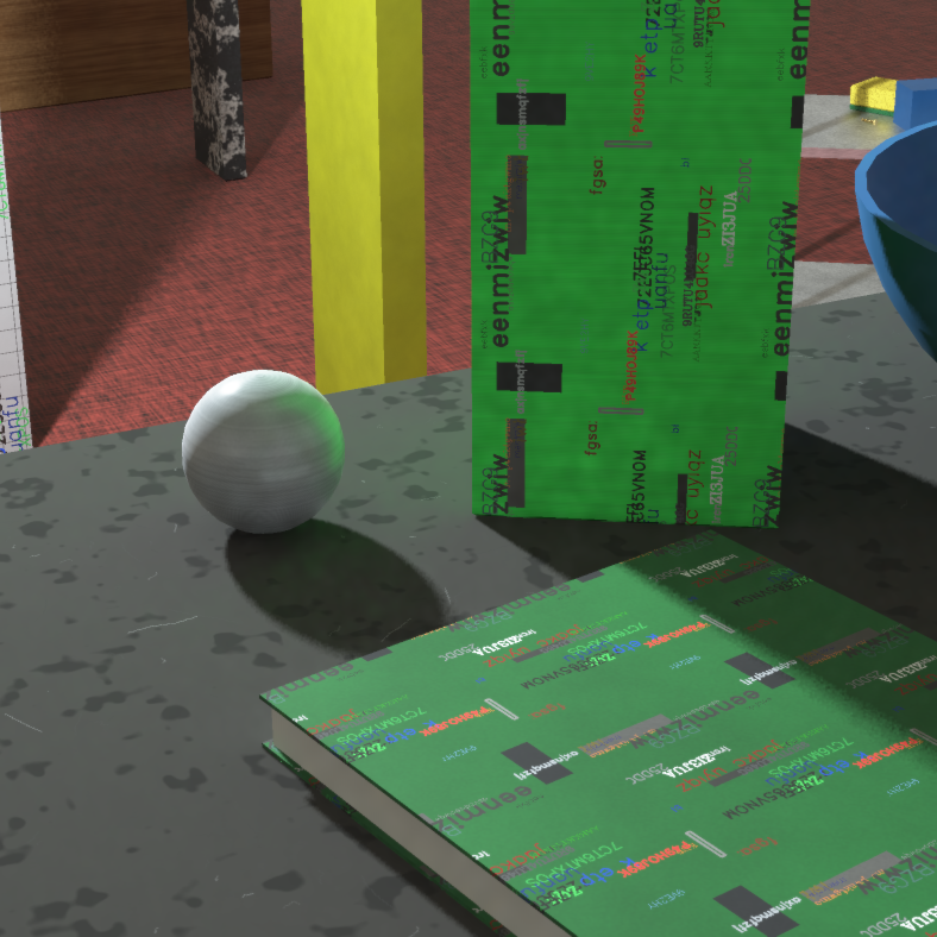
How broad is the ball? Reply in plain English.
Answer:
3.9 centimeters
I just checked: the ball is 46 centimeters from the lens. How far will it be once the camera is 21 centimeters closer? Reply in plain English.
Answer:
That would be 25 centimeters.
